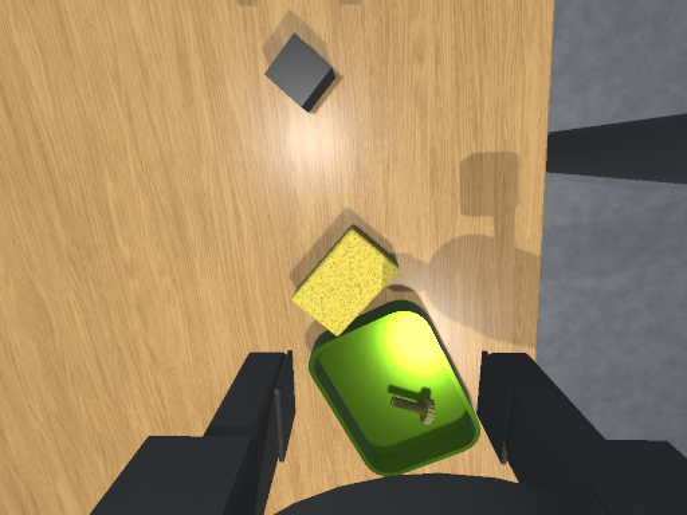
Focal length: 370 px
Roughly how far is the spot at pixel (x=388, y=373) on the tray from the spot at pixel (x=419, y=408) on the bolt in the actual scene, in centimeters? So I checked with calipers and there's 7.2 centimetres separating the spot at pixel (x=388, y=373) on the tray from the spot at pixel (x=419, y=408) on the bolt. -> Straight line: 7.2 centimetres.
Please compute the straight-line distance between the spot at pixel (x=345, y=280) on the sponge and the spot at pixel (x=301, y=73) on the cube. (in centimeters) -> I get 27.5 centimetres.
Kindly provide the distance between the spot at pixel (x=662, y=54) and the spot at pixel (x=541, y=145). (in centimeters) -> I get 171 centimetres.
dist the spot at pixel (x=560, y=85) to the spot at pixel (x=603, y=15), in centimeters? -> Straight line: 30.3 centimetres.
